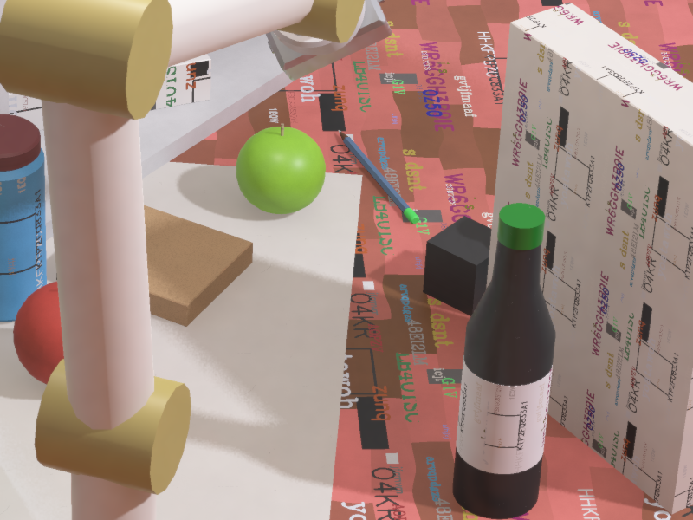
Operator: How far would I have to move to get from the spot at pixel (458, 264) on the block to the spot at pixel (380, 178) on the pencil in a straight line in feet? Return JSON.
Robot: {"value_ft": 0.6}
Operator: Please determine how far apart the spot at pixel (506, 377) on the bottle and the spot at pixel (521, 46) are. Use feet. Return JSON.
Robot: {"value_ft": 0.8}
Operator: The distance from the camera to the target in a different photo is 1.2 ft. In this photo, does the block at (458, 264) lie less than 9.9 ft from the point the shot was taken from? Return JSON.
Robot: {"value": true}
